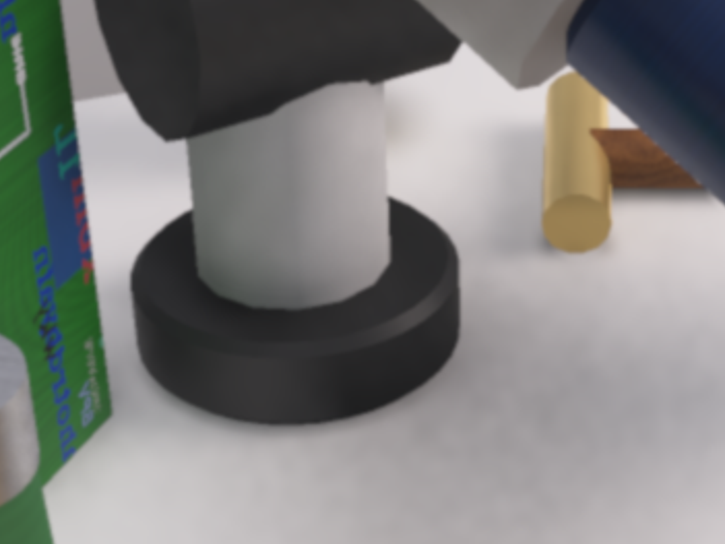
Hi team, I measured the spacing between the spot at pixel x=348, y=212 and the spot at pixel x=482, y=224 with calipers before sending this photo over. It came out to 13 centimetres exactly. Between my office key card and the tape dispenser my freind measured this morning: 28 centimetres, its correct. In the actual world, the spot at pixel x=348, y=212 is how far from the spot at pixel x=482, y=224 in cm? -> 13cm.
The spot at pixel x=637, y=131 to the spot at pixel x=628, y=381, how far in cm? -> 13.8cm.
